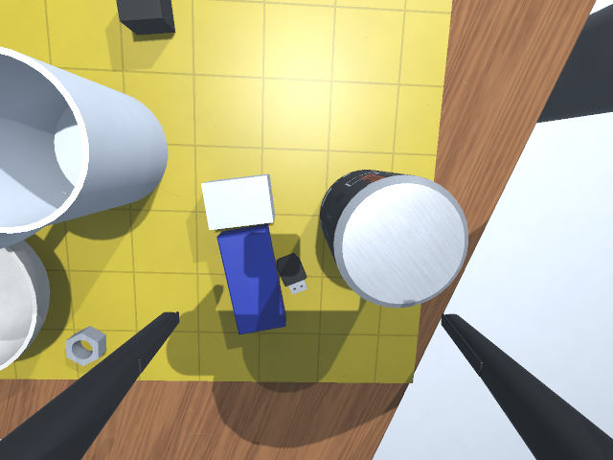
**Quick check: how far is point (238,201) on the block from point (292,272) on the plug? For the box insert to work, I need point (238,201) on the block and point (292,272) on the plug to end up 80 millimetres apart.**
I get 77 millimetres.

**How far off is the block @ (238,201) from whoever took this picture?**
264 millimetres from the camera.

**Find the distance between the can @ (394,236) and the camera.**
193 millimetres, roughly.

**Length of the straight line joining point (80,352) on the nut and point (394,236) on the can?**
I'd say 282 millimetres.

